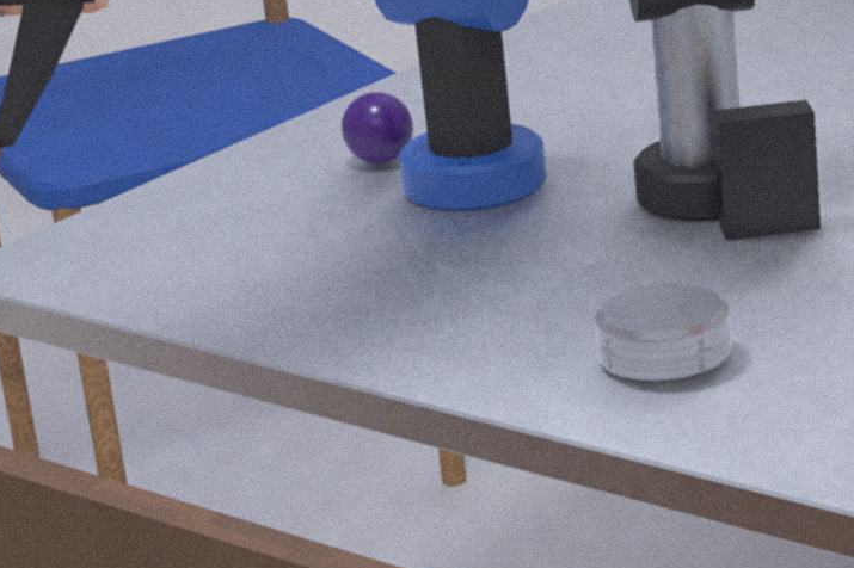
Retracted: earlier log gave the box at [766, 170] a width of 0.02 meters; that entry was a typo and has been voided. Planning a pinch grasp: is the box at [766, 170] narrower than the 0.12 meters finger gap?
Yes
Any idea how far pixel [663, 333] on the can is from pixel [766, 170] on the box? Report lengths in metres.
Around 0.25 meters
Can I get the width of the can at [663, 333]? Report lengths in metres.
Around 0.08 meters
